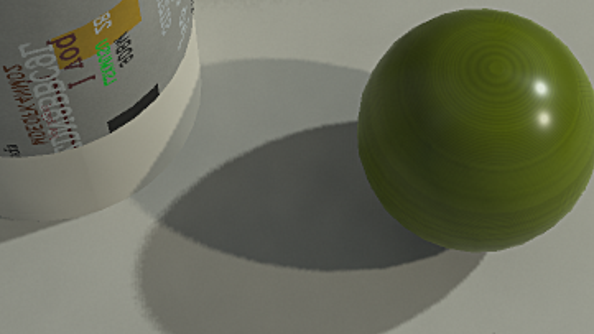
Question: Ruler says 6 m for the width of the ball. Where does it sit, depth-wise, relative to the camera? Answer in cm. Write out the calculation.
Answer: 6 m can't be right, so I'll go by the picture.
Physical size ~ 6.4 cm
Endpoints: (370, 185), (586, 76)
Size in the image = sqrt((586 - 370)**2 + (185 - 76)**2) = 242 px
Focal length ~ 1290 px
Distance = focal length * physical size / size in the image = 1290 * 6.4 / 242 = 34.1 cm
